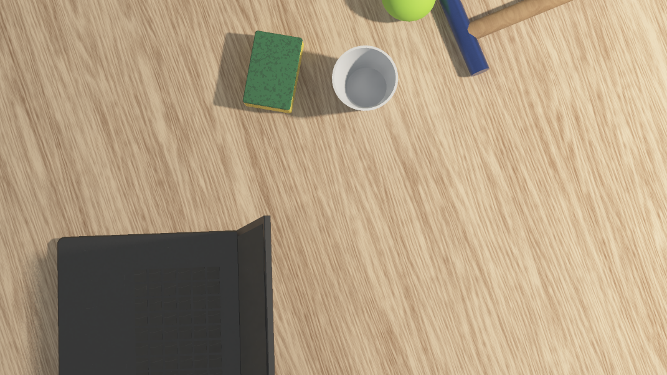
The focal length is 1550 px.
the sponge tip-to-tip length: 10 cm
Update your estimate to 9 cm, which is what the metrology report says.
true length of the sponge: 9 cm
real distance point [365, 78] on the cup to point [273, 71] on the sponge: 11 cm
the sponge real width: 6 cm
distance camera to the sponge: 182 cm
